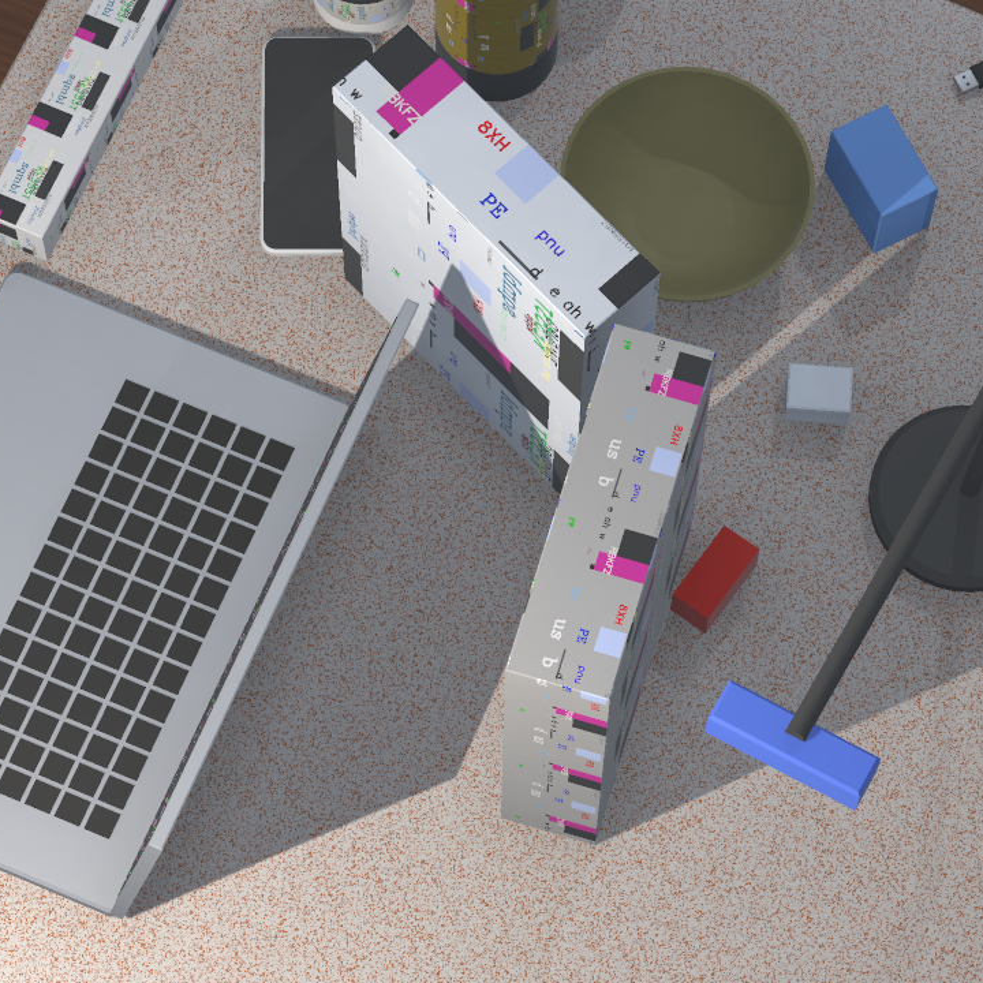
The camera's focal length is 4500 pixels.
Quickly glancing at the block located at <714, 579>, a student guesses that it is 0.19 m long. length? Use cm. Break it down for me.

Depth ≈ 265.1 cm
Opposite edges: (685, 618), (744, 540)
Apparent size = sqrt((744 - 685)^2 + (618 - 540)^2) = 98 px
Real size = depth * apparent size / focal length = 265.1 * 98 / 4500 = 5.8 cm
